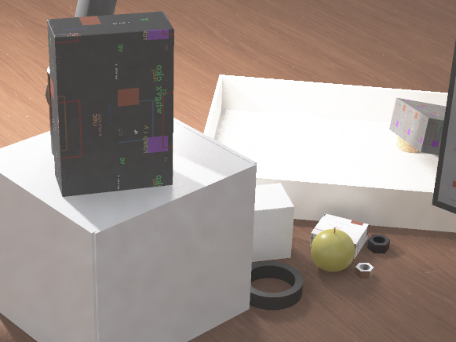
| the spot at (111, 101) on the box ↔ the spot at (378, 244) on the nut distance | 0.61 m |
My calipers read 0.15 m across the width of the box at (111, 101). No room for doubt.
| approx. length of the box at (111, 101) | 0.23 m |
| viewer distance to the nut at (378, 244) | 1.92 m |
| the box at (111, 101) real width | 0.15 m |
